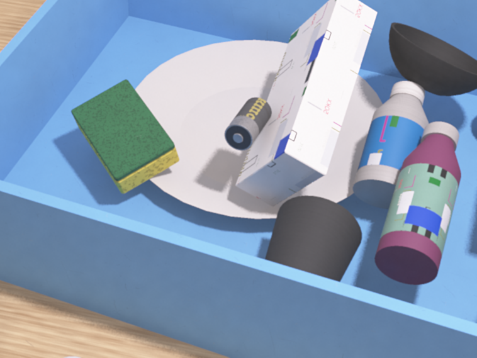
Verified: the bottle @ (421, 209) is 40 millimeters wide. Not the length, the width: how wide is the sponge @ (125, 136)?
roughly 54 millimeters
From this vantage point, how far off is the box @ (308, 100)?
roughly 637 millimeters
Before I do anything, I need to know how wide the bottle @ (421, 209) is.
40 millimeters
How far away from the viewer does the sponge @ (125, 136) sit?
roughly 696 millimeters
